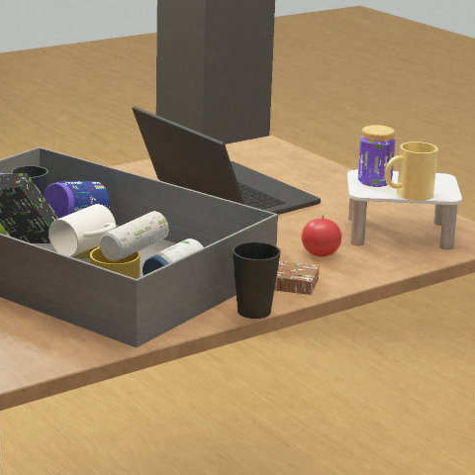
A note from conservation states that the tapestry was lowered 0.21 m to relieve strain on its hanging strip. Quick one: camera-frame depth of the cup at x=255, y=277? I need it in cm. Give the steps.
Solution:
Real size ~ 6.9 cm
Opposite edges: (235, 280), (275, 280)
Apparent size = 275 - 235 = 40 px
Focal length ~ 1370 px
Distance from the camera = focal length * real size / apparent size = 1370 * 6.9 / 40 = 236.3 cm
